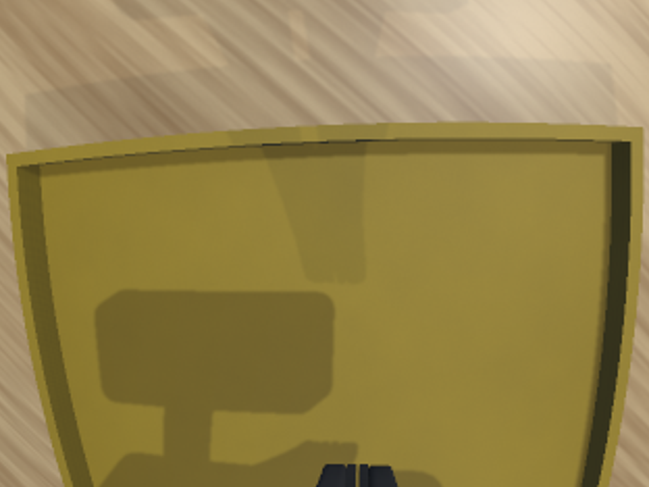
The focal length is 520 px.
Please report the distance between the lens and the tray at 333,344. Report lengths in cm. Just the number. 16.1
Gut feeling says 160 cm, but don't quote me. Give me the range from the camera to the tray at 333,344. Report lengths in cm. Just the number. 16.1
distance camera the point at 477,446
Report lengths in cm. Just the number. 16.3
